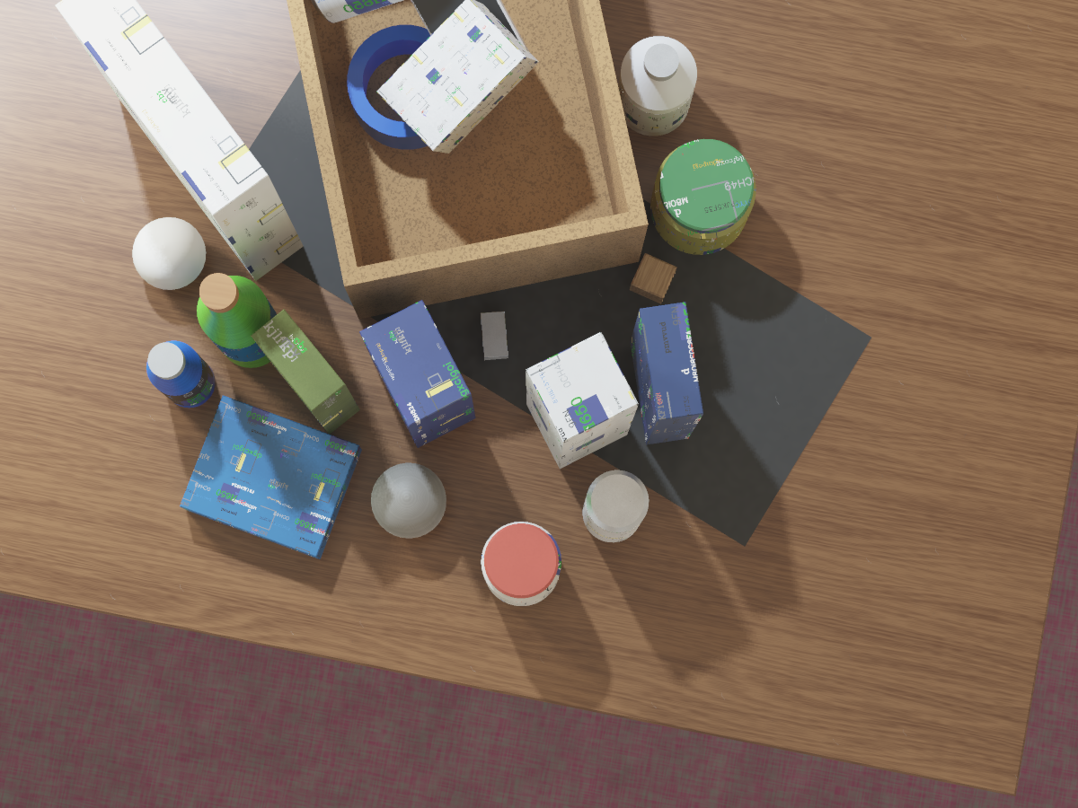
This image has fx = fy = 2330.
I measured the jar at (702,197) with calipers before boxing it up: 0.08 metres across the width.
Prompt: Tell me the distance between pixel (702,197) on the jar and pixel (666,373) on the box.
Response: 0.18 metres

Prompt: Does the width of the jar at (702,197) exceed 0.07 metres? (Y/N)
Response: Y

